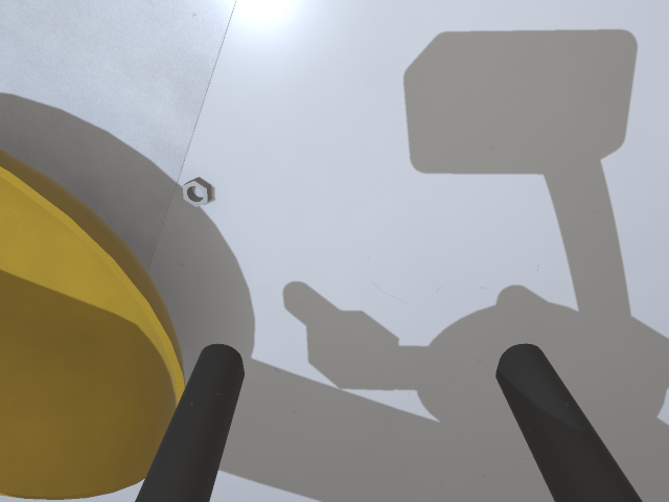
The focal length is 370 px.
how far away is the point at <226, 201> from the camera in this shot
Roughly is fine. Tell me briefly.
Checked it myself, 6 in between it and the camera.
You said it's 6 in.

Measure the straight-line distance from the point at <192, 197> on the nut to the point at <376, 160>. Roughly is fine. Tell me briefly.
It comes to 3 in.

